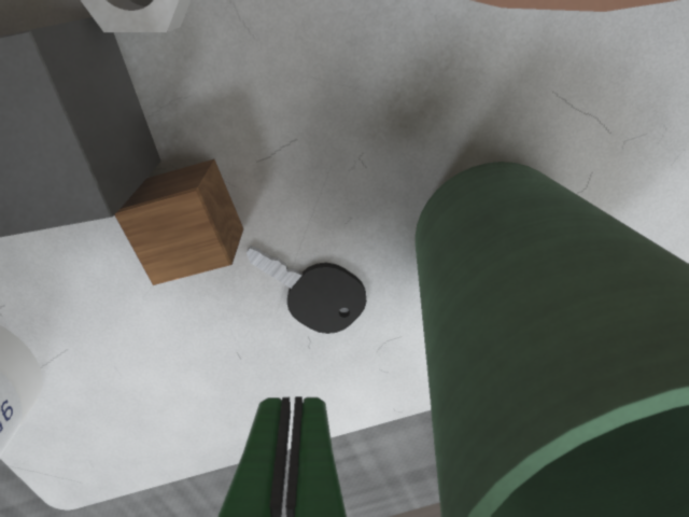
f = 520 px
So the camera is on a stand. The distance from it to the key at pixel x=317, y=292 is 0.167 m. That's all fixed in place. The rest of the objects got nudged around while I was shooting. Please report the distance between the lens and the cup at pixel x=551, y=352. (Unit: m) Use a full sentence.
The distance from the camera to the cup at pixel x=551, y=352 is 0.072 m.
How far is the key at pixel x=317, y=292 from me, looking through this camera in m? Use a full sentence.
The depth at the key at pixel x=317, y=292 is 0.167 m.
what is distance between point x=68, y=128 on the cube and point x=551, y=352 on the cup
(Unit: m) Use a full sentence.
Taking depth into account, point x=68, y=128 on the cube and point x=551, y=352 on the cup are 0.098 m apart.
